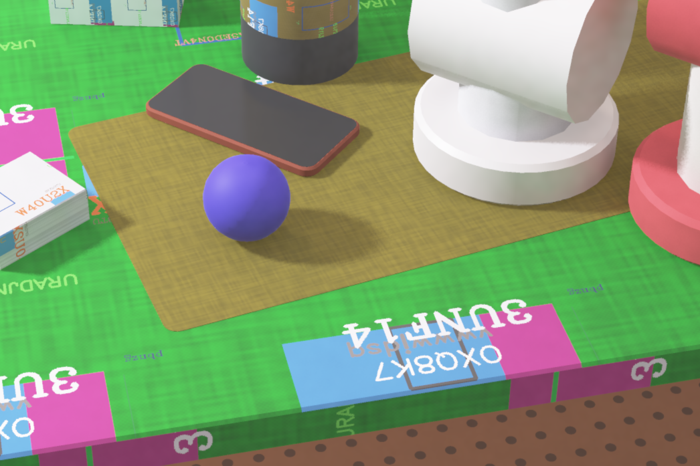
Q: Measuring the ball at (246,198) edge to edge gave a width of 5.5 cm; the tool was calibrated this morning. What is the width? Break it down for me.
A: True size ≈ 5.5 cm (as stated)
So the width is 5.5 cm.
